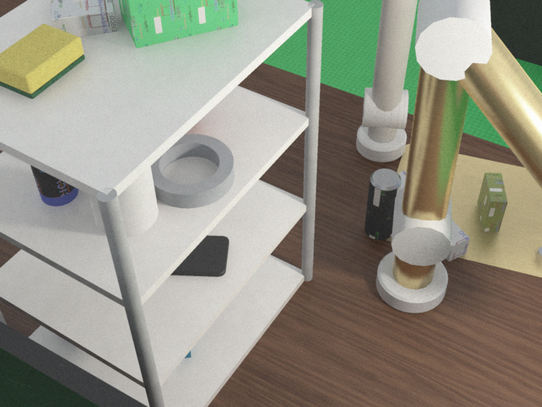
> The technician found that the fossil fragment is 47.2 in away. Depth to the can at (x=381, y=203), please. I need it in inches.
I'd estimate 51.4 in.
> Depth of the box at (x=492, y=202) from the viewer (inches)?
Close to 52.5 in.
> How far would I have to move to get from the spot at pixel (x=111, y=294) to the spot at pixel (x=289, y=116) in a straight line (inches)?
approx 14.4 in
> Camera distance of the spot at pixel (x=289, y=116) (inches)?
Roughly 41.8 in.
